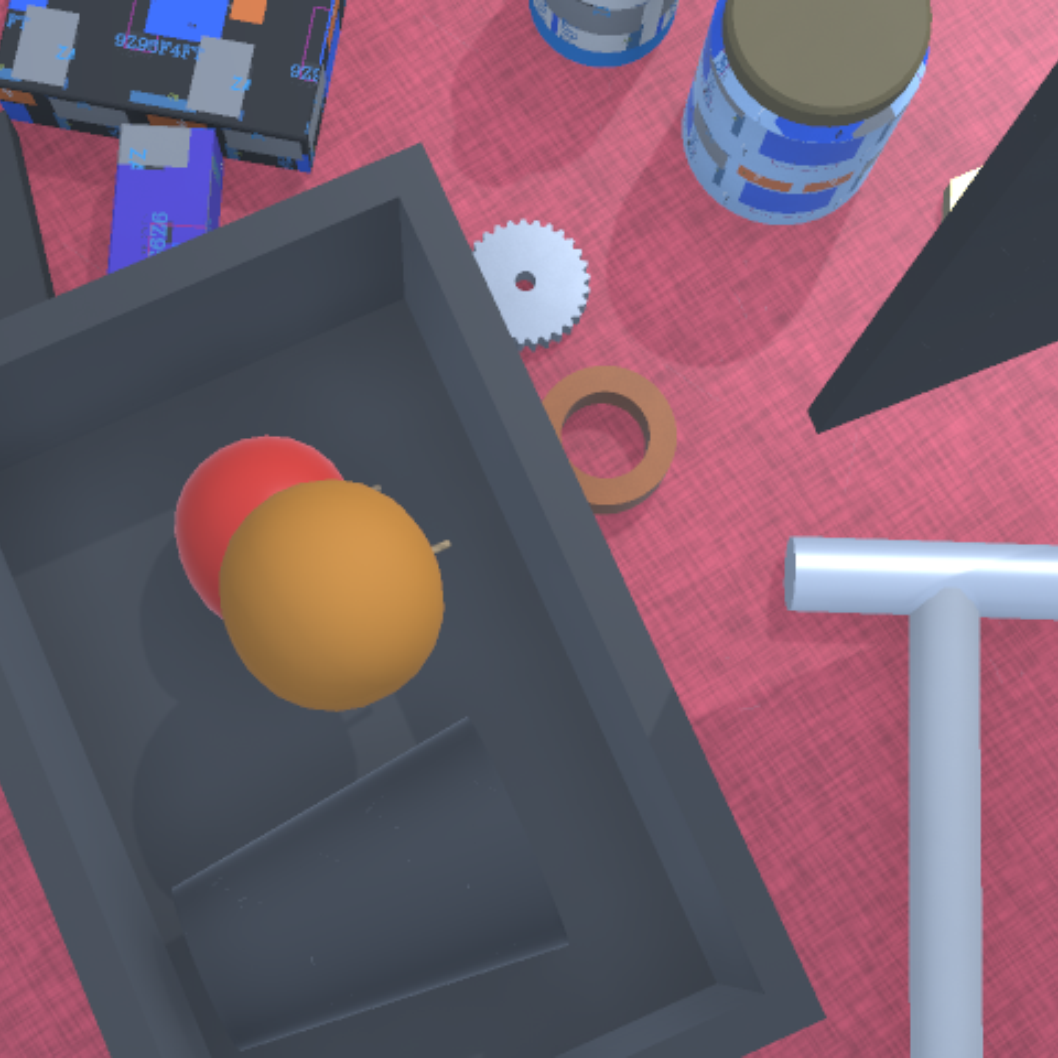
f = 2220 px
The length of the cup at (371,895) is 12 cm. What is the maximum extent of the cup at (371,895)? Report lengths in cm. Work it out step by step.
True span = 12.0 cm, as given
No estimate is needed, so the answer is 12.0 cm.
